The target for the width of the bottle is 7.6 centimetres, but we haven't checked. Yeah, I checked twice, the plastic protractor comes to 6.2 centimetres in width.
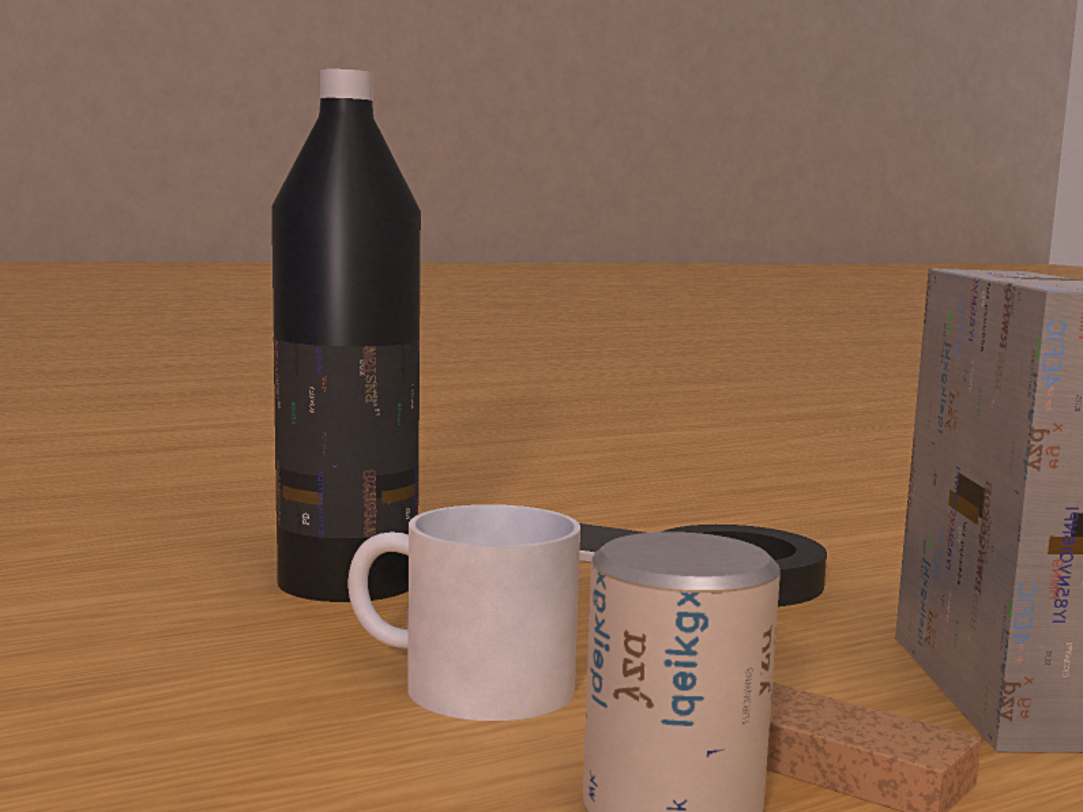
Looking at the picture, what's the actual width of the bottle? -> 8.5 centimetres
